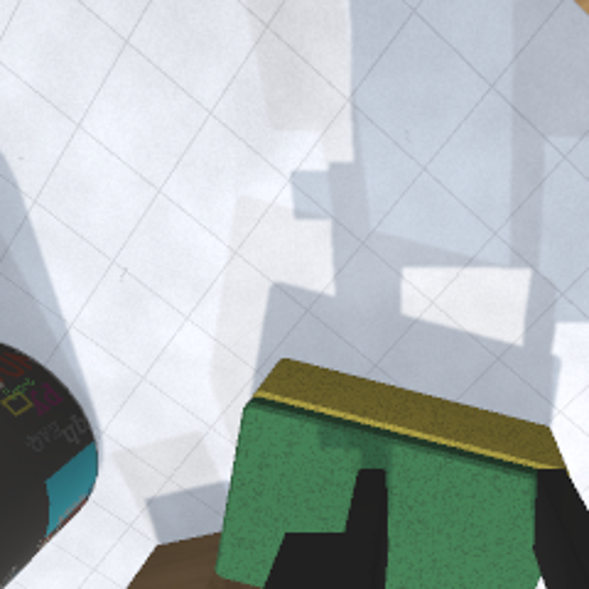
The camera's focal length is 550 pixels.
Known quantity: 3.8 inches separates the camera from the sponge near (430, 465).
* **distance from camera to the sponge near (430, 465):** 3.8 inches
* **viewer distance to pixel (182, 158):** 4.8 inches
